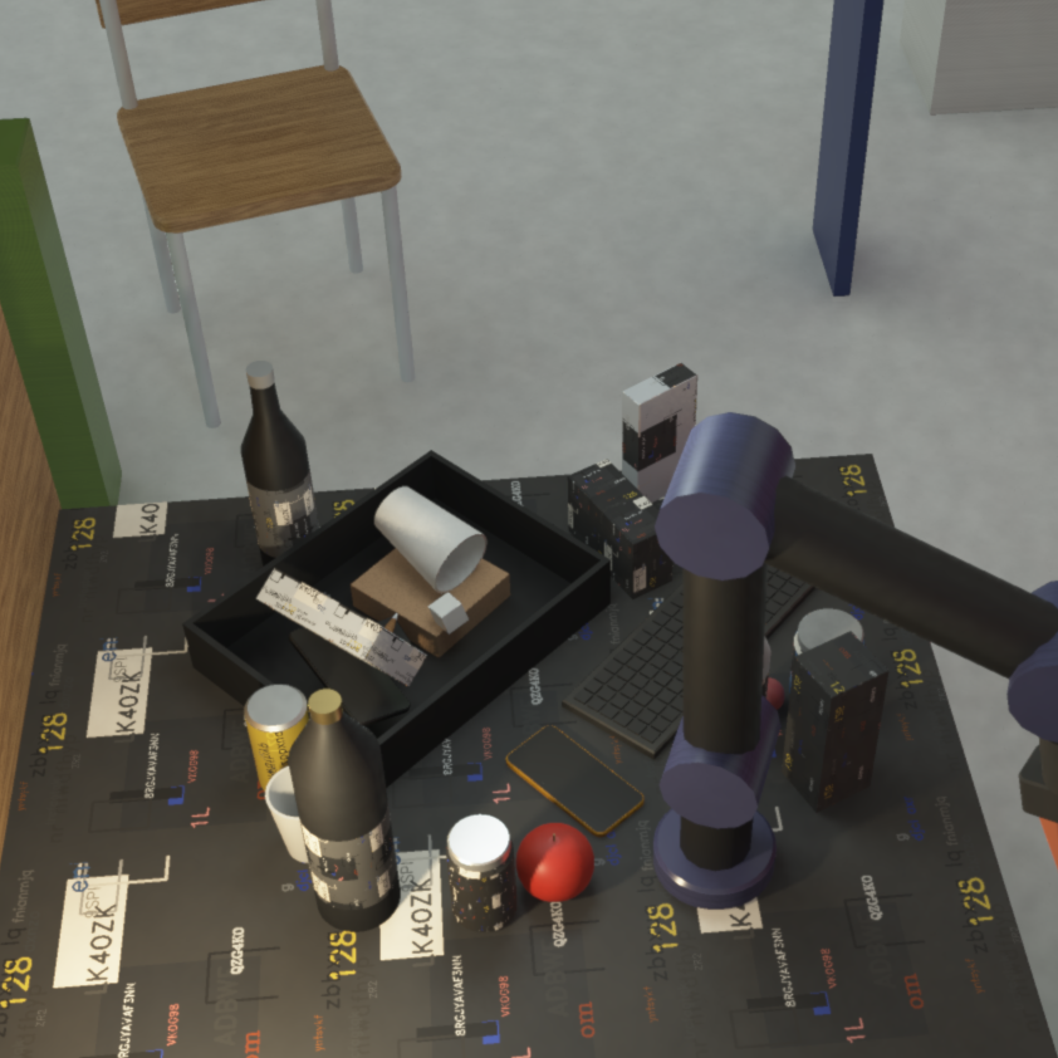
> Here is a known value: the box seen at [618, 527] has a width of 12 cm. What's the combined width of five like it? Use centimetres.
60 cm
